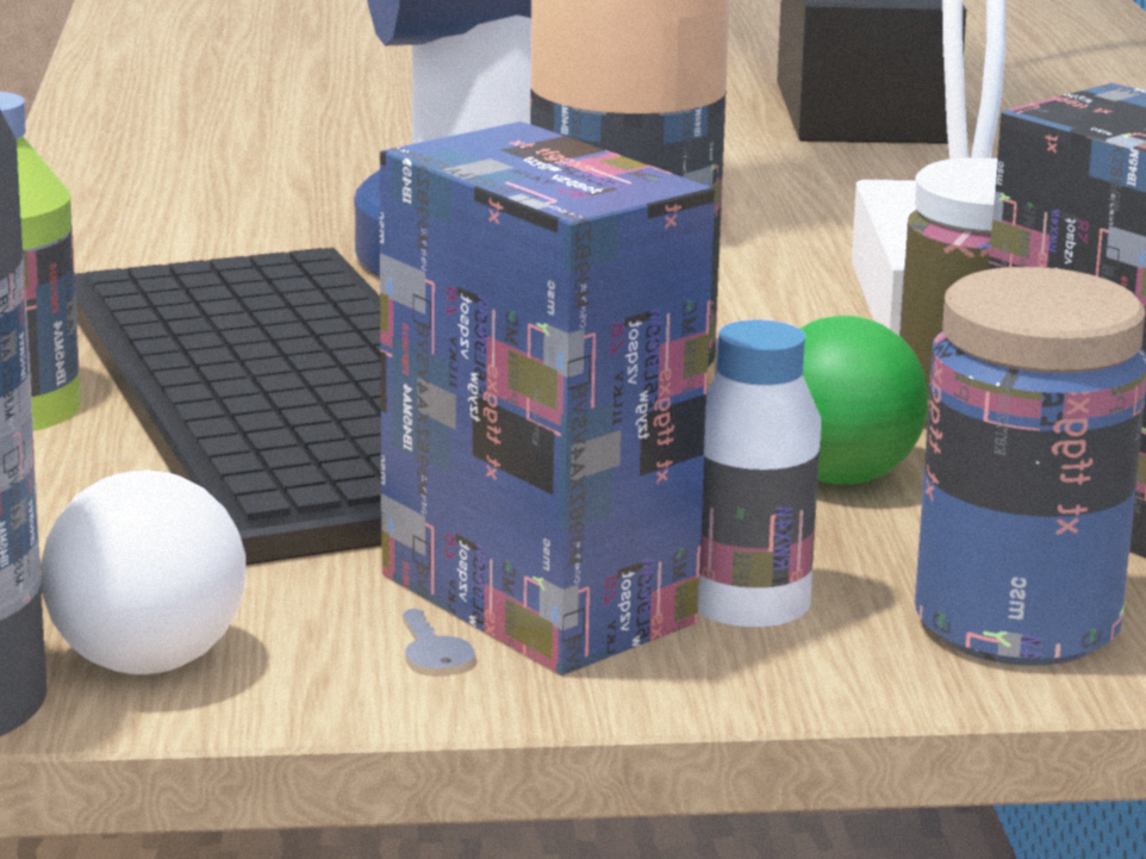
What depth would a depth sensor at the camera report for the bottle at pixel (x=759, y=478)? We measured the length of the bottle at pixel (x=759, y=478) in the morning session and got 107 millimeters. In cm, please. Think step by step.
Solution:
True span = 10.7 cm (your figure)
Edge pixels: (754, 626), (767, 320)
Apparent span = sqrt((767 - 754)**2 + (626 - 320)**2) = 306 px
Focal length ~ 2640 px
Distance from the camera = focal length * true span / apparent span = 2640 * 10.7 / 306 = 92.3 cm
